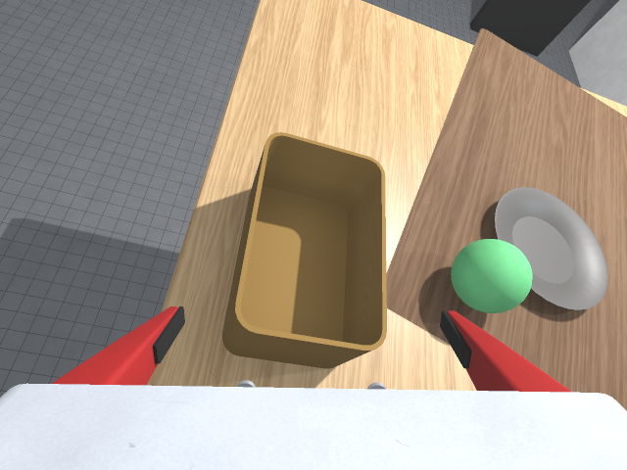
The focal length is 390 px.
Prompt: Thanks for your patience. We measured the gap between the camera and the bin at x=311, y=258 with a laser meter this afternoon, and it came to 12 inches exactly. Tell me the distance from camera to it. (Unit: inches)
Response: It's 12 inches away.

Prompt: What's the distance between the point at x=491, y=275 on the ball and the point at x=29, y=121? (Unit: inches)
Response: 44.3 inches

